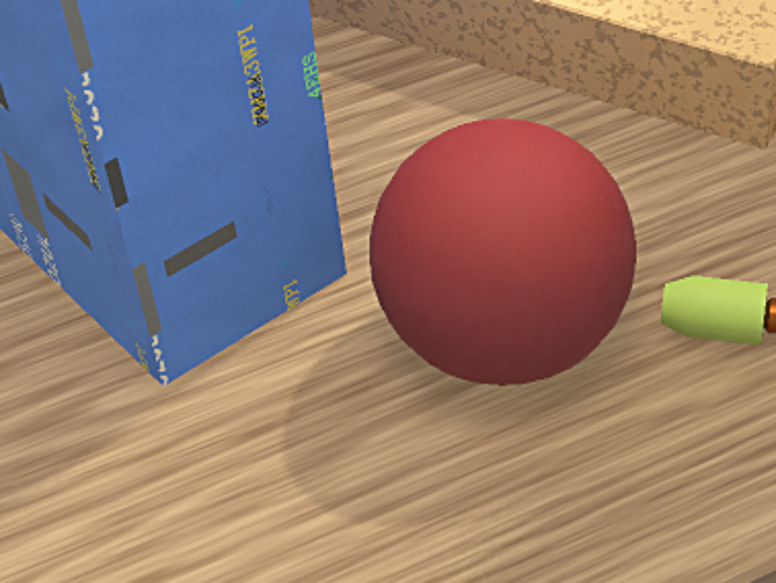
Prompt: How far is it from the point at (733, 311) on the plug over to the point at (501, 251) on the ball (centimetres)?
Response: 7.4

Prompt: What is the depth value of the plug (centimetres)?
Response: 46.7

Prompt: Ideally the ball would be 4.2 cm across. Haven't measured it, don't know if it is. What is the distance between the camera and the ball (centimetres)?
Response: 42

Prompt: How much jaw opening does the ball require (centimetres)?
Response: 6.3

